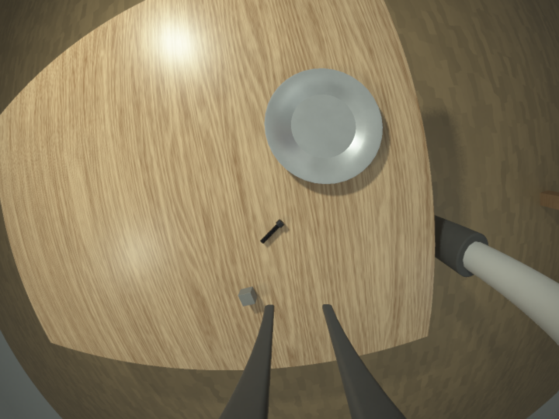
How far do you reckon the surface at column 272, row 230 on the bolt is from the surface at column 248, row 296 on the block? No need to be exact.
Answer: 12 cm
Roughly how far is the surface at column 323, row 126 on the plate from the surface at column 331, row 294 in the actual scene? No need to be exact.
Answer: 28 cm
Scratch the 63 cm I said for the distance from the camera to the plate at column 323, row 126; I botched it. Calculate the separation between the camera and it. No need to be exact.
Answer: 35 cm
